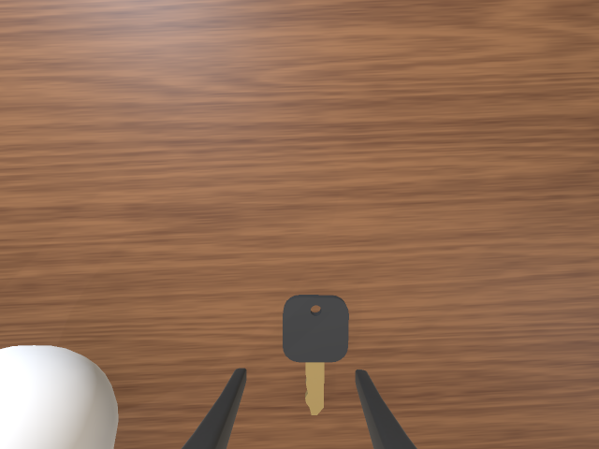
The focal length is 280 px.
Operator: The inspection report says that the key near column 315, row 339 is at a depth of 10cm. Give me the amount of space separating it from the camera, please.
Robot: 10cm
